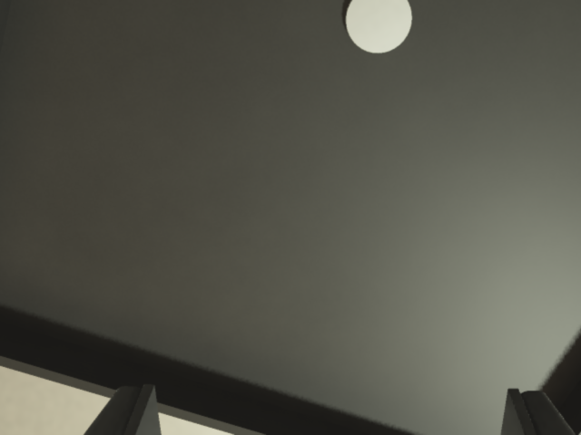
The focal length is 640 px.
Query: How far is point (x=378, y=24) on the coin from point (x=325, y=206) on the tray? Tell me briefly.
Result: About 64 mm apart.
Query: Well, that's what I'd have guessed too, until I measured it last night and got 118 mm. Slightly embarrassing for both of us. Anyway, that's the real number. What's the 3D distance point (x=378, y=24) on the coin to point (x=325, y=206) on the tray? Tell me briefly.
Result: 118 mm
